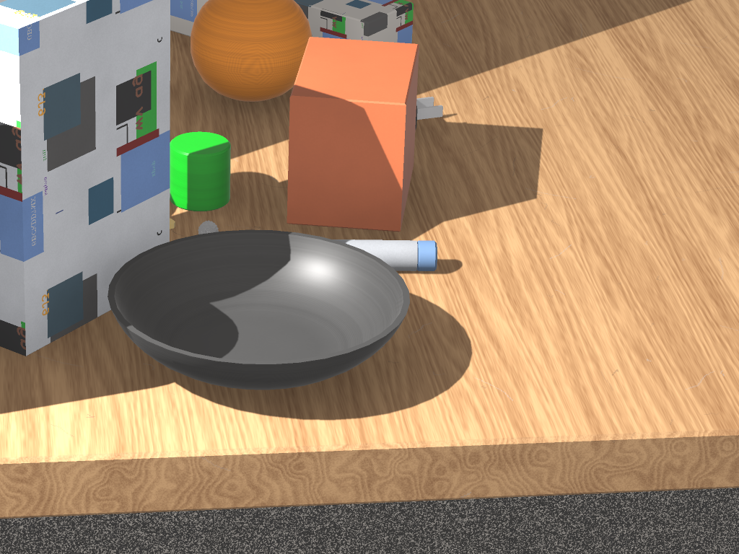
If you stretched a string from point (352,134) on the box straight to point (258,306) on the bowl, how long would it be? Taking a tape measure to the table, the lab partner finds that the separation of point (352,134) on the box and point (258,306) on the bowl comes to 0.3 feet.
0.3 feet
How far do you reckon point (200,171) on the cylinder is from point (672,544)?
roughly 2.7 feet
